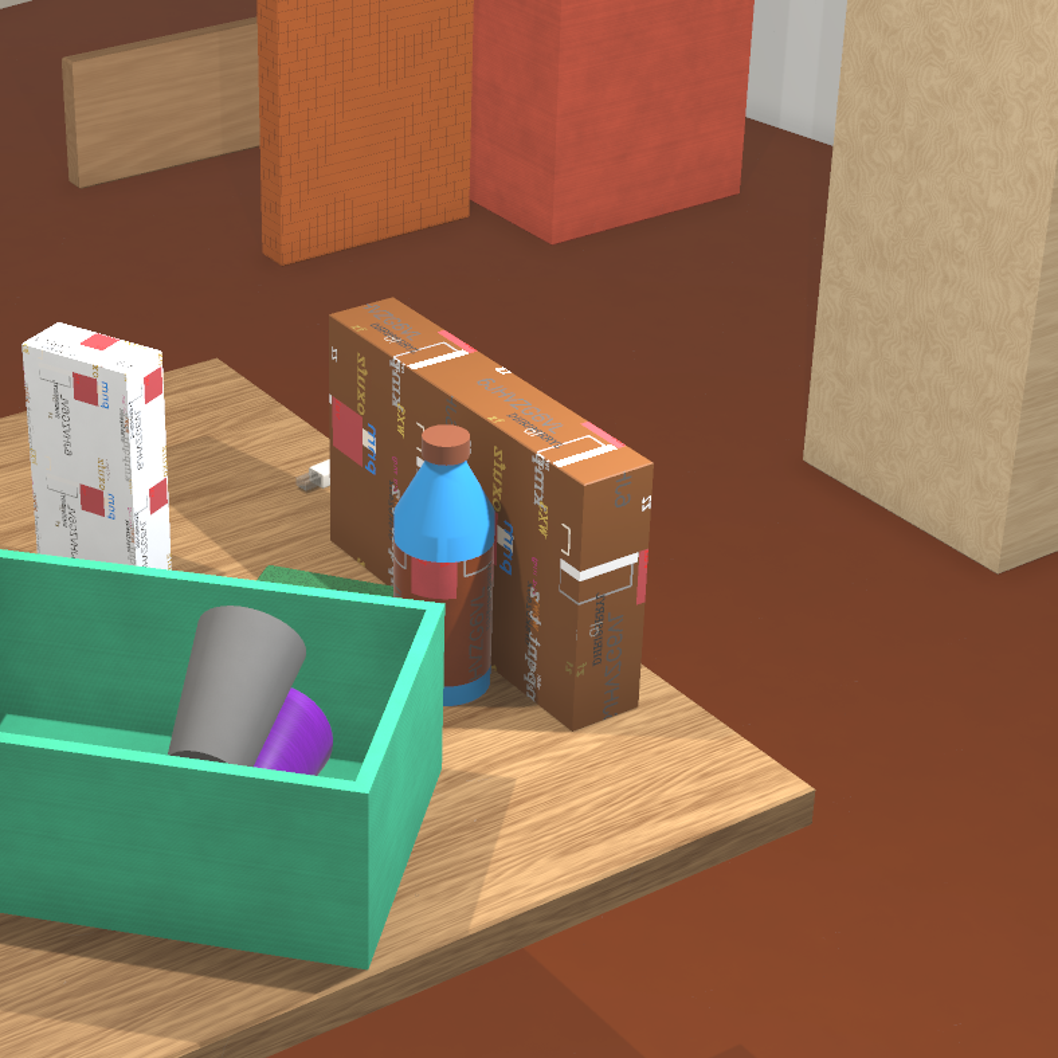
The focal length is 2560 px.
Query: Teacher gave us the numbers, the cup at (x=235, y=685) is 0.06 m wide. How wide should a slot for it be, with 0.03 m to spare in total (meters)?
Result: 0.09 m
